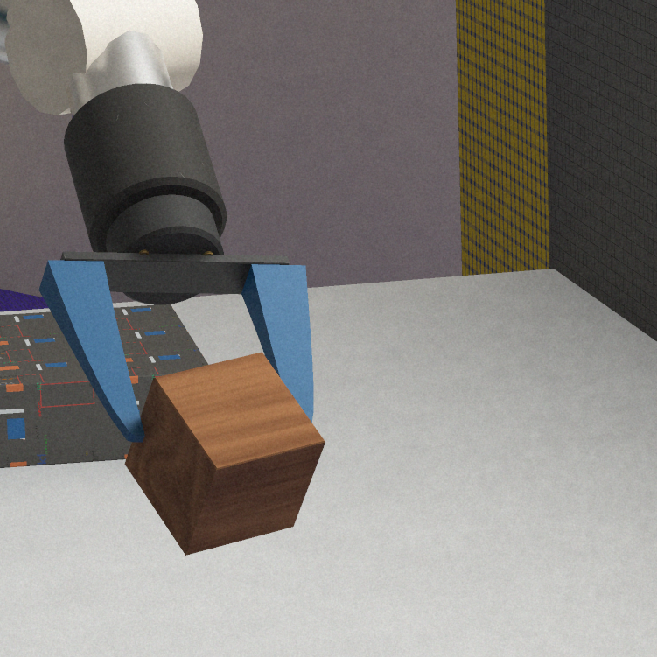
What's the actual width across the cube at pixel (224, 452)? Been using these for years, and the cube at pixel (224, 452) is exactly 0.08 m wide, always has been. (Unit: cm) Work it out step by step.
Real size ≈ 8.0 cm (as stated)
No estimate is needed, so the answer is 8.0 cm.
